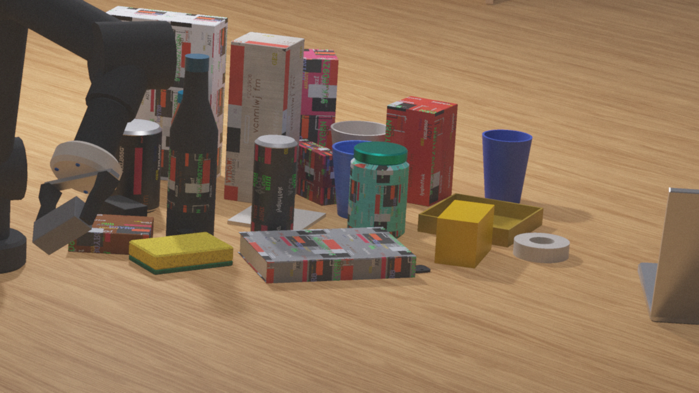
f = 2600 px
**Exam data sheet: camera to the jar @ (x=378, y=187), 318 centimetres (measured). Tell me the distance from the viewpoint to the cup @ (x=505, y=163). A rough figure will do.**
338 centimetres

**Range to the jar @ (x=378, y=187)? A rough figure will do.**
318 centimetres

